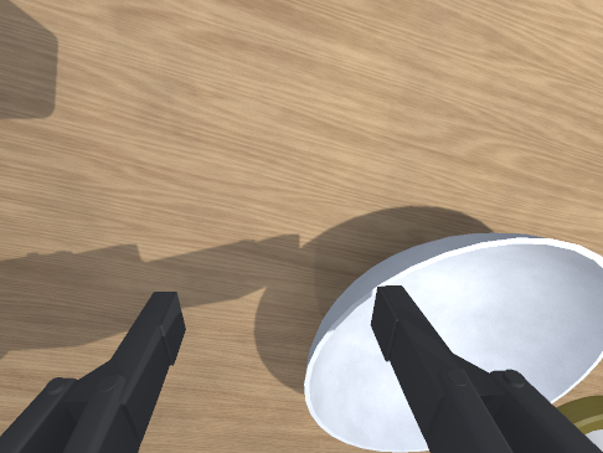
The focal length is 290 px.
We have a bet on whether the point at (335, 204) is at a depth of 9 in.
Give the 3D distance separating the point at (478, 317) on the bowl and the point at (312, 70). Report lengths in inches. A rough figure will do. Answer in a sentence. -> As the crow flies, the point at (478, 317) on the bowl to the point at (312, 70) is 8 in.
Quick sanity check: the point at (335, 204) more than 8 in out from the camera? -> No.
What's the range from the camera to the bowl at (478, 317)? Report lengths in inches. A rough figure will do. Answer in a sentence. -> The depth of the bowl at (478, 317) is 9 in.
